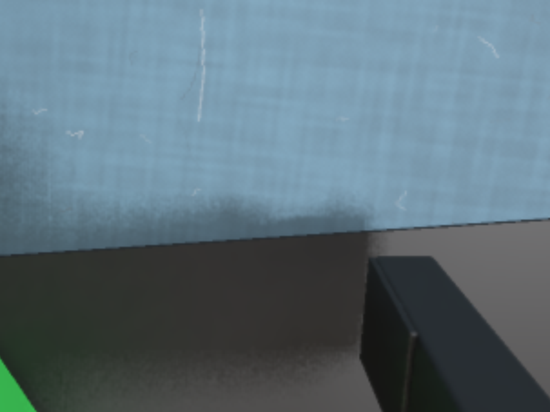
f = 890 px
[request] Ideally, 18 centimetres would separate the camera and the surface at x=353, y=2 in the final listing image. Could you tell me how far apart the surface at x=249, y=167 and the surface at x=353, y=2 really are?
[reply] 3 centimetres
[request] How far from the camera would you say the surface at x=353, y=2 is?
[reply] 13.3 centimetres
